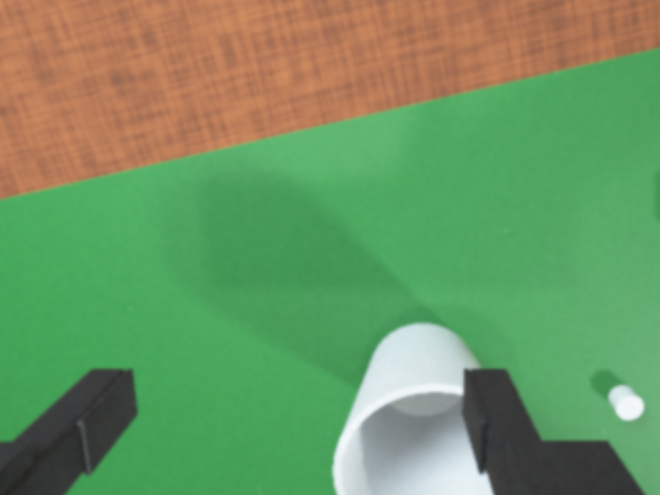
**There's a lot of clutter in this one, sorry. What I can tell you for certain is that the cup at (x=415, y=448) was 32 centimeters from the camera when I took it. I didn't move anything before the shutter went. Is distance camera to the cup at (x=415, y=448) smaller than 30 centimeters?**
no

